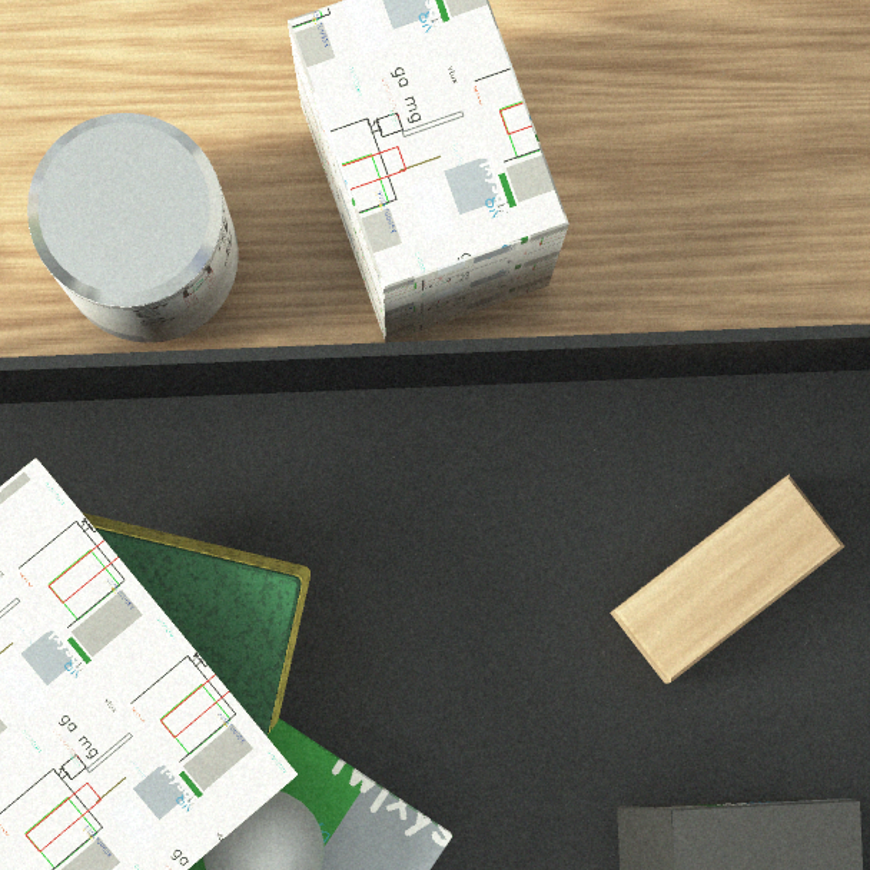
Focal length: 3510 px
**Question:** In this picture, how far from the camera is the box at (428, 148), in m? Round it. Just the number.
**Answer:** 1.15

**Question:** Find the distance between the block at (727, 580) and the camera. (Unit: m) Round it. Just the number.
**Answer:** 1.27

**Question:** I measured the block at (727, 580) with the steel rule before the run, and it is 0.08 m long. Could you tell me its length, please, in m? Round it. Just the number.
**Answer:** 0.08

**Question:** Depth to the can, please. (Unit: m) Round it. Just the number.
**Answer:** 1.15

